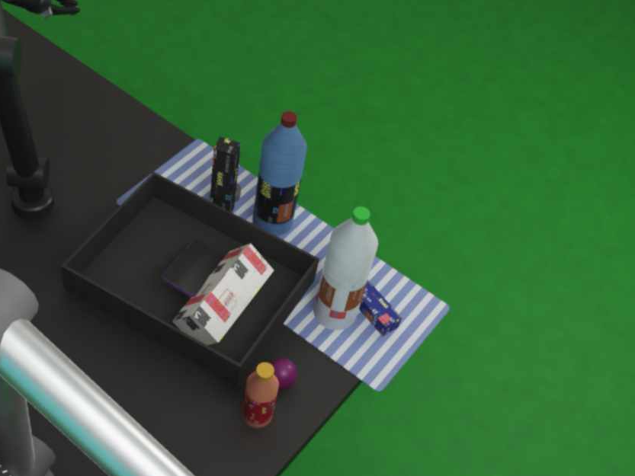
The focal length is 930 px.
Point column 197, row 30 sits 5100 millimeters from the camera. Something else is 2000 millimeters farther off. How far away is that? 7100 millimeters.
